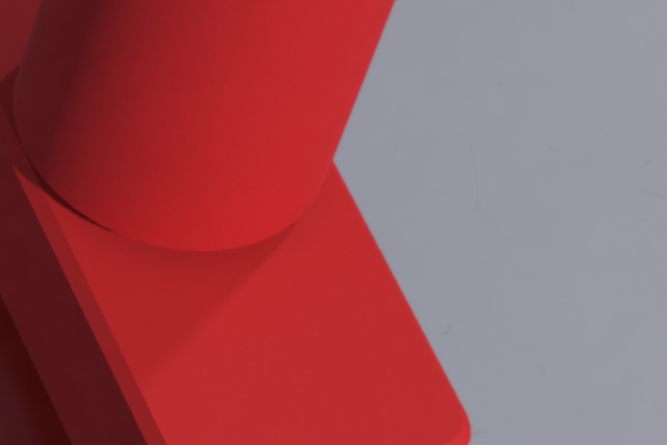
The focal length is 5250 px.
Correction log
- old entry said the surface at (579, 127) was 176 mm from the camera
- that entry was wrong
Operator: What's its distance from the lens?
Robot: 2284 mm
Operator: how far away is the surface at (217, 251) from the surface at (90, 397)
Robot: 31 mm
